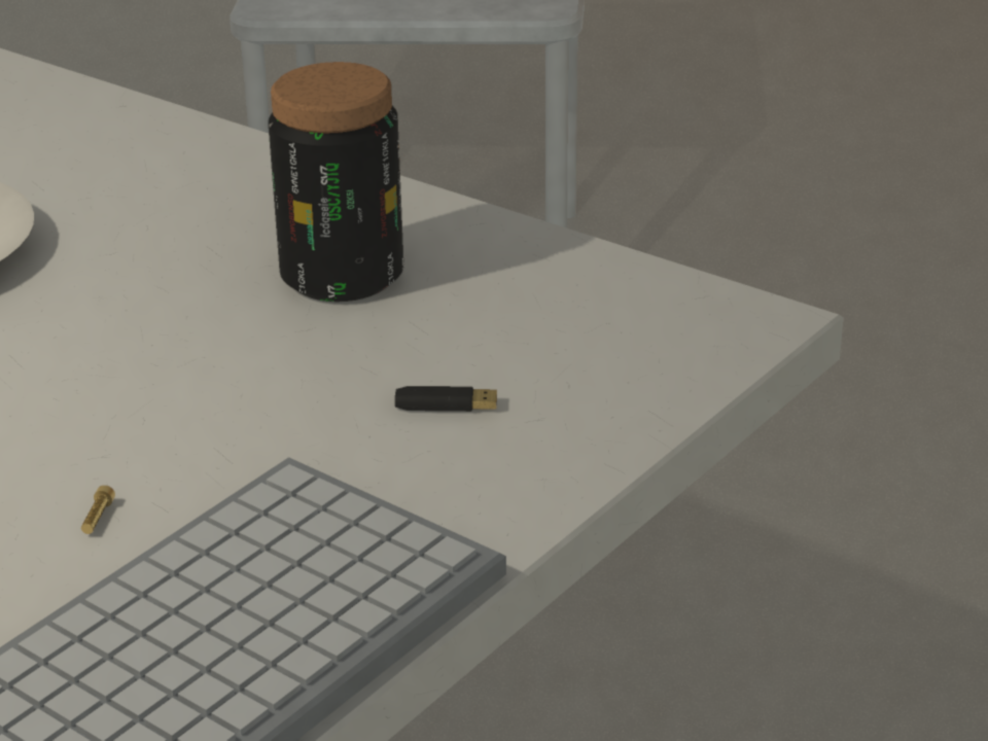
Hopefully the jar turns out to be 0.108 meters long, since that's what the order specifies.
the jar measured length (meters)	0.13
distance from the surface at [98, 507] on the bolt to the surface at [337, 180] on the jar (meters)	0.236
